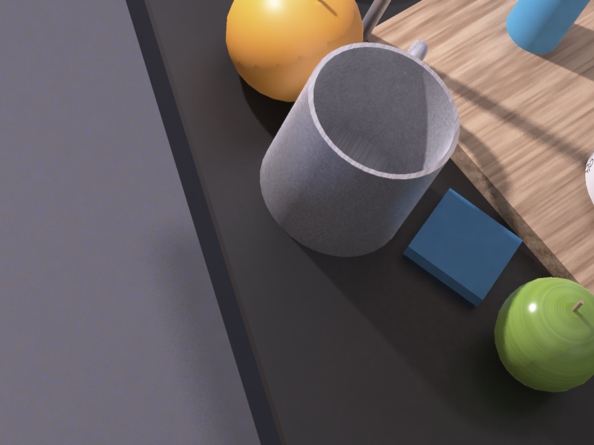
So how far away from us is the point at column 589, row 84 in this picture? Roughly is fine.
1.3 m
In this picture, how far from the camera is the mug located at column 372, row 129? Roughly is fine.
1.3 m
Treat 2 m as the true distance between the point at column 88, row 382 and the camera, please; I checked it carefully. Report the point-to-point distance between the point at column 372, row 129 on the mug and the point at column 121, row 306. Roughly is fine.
0.9 m
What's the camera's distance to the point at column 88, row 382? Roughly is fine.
2 m
